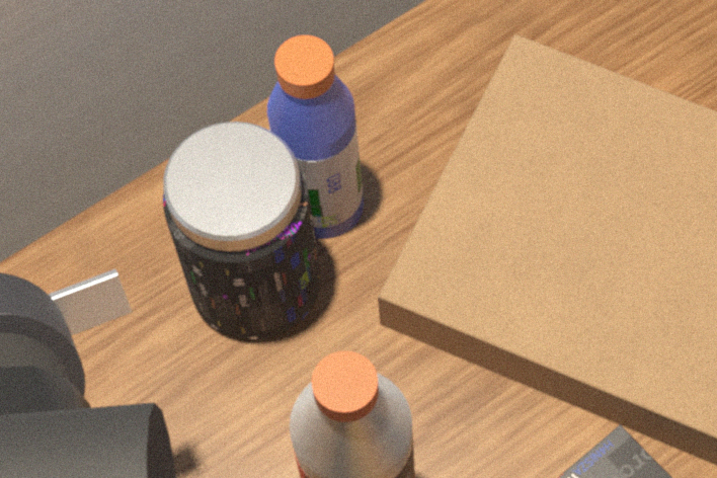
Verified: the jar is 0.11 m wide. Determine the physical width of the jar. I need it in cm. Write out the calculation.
Real size = 11.0 cm (given)
No estimate is needed, so the answer is 11.0 cm.
